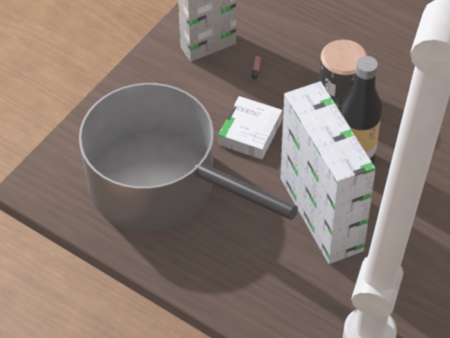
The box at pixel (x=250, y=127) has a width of 0.08 meters.
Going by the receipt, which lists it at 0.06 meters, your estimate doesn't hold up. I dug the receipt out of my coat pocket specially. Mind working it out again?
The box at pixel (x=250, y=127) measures 0.06 meters across.
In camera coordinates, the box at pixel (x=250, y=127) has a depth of 1.49 meters.
